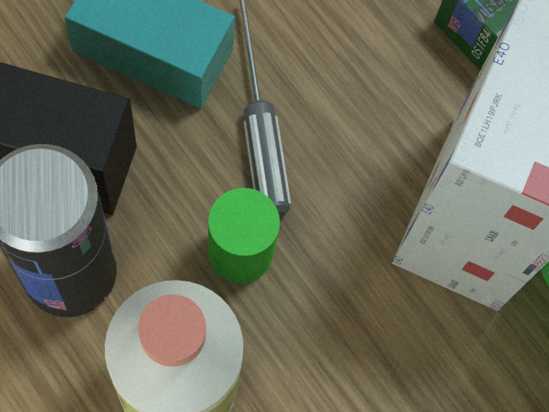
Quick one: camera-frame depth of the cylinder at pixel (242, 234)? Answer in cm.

59.8cm

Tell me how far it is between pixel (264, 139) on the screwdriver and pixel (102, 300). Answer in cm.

13.1cm

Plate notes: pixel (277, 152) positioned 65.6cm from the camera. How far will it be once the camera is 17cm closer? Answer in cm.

48.6cm

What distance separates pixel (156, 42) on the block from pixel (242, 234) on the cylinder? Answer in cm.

12.9cm

